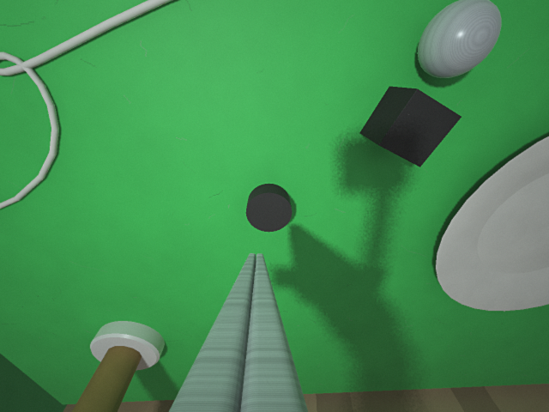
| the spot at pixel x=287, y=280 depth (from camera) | 27 centimeters |
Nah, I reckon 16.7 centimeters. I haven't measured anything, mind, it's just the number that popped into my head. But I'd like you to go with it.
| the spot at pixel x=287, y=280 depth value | 27 centimeters |
